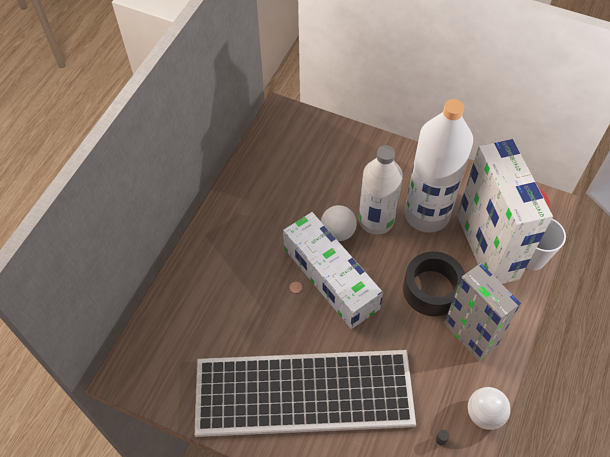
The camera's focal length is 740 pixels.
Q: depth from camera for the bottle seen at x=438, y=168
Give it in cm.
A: 122 cm
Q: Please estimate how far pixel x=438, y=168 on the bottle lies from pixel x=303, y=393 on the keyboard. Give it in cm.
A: 43.4 cm
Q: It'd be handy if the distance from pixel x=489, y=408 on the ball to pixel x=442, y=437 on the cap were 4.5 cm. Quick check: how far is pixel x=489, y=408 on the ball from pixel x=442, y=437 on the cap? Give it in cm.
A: 8.7 cm
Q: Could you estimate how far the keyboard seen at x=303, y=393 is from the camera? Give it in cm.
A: 121.8 cm
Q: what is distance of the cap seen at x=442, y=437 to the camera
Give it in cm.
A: 116.4 cm
